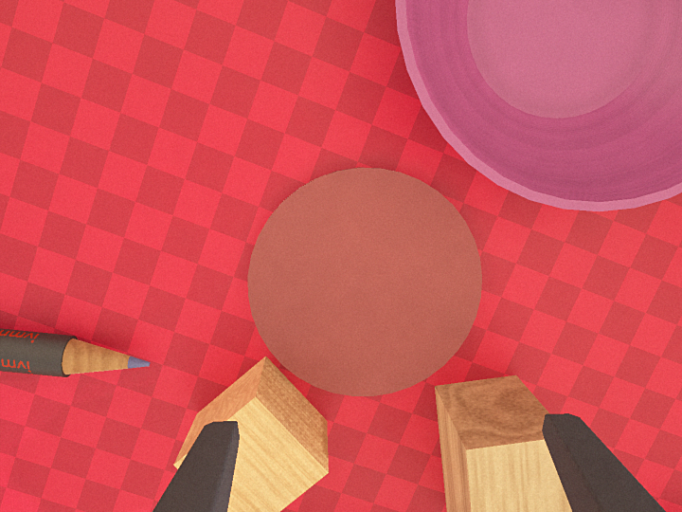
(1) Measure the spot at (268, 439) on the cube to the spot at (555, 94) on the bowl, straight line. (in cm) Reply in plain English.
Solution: I get 15.9 centimeters.
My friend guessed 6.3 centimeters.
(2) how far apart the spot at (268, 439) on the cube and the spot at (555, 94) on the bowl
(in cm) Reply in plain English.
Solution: Somewhere around 15.9 centimeters.
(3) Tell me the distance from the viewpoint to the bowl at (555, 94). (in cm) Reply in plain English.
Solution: The depth is 20.3 centimeters.
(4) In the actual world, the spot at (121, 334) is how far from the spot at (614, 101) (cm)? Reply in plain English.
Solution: roughly 20.5 centimeters
